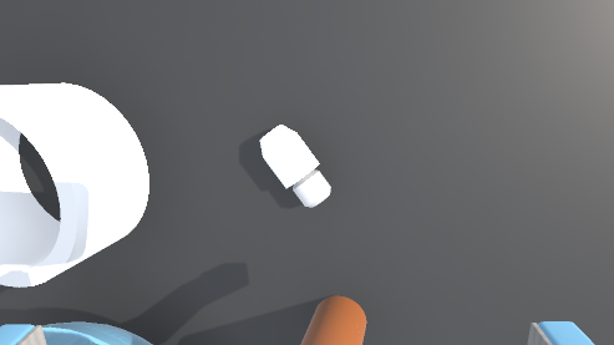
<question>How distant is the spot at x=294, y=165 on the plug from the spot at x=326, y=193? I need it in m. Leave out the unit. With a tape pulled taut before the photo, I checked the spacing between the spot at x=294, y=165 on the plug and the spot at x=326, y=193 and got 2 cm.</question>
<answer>0.02</answer>
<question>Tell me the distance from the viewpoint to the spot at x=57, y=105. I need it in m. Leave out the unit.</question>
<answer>0.188</answer>
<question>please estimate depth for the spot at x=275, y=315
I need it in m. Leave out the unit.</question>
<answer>0.221</answer>
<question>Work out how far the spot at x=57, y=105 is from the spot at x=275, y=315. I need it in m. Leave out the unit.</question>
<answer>0.149</answer>
